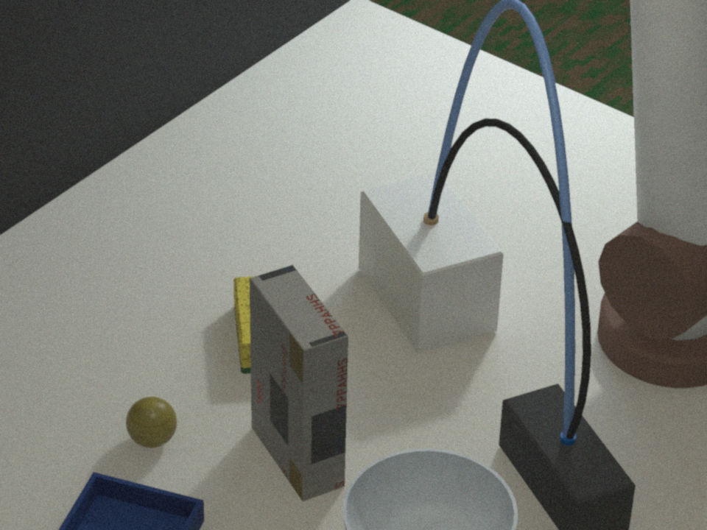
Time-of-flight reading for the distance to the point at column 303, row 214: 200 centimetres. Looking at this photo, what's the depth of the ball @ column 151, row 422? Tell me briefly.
The camera sees the ball @ column 151, row 422 at a depth of 173 centimetres.
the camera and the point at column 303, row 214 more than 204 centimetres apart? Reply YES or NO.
NO
